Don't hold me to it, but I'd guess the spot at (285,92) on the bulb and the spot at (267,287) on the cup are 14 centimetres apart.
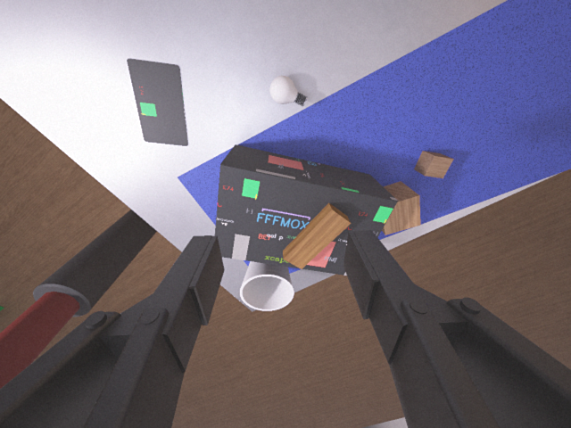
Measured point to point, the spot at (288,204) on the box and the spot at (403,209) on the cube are 15.5 centimetres apart.
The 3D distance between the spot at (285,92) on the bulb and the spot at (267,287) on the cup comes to 27 centimetres.
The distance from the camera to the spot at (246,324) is 194.8 centimetres.
